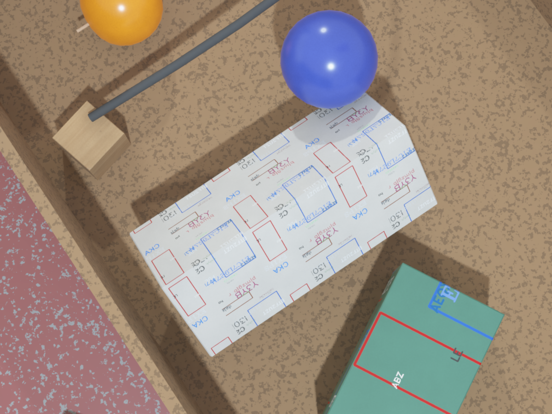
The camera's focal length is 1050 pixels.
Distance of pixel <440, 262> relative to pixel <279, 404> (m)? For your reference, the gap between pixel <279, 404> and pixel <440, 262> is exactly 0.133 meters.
0.133 meters
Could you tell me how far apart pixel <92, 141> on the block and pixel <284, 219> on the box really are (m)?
Roughly 0.139 meters
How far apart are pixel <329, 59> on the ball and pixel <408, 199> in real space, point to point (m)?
Roughly 0.097 meters
